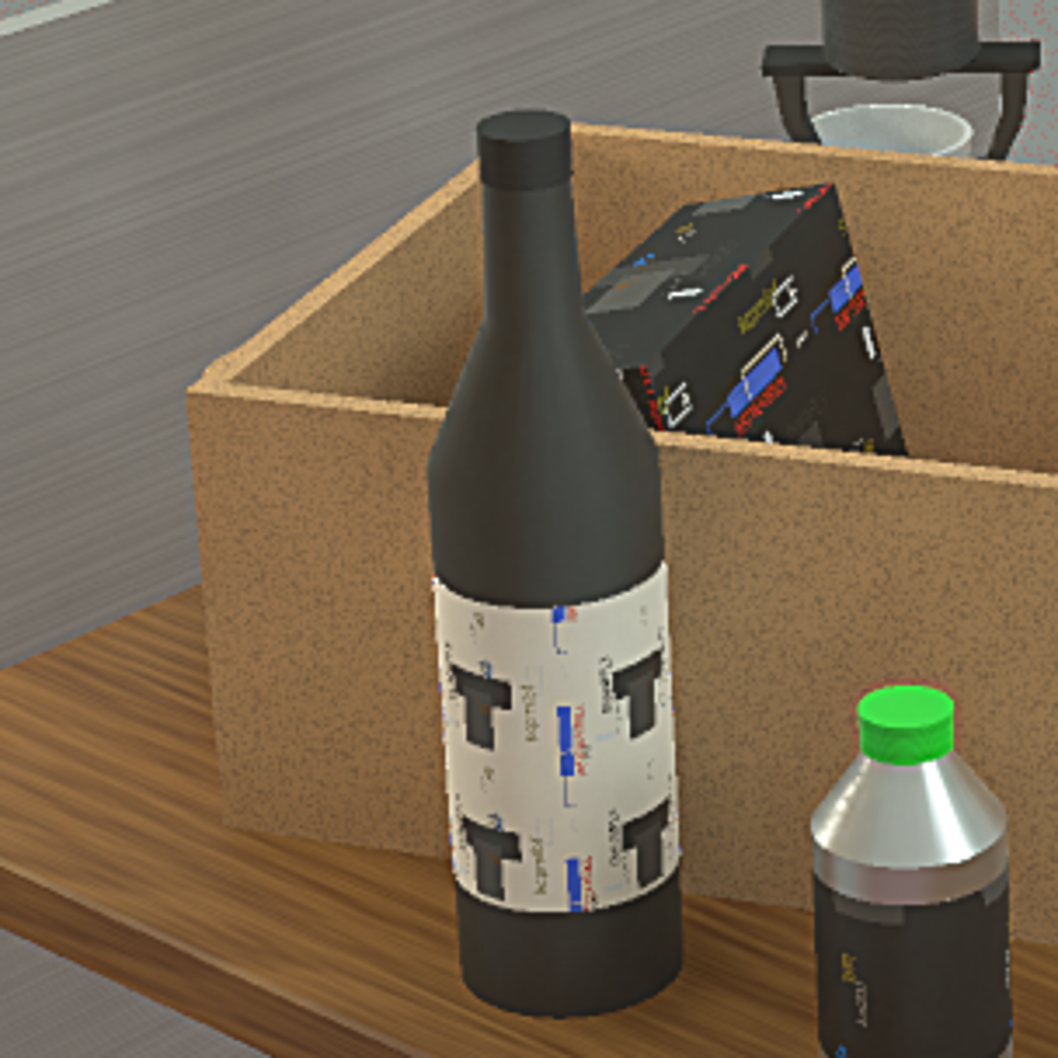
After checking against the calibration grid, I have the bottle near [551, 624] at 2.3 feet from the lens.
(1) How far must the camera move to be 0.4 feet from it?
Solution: 1.9 feet
